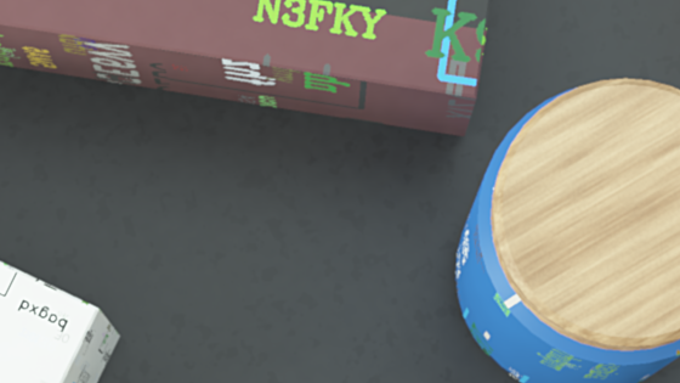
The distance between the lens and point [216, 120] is 76.5 centimeters.
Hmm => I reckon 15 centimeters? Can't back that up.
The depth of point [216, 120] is 76.5 centimeters.
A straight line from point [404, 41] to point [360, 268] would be 8.5 centimeters long.
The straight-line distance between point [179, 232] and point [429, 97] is 9.6 centimeters.
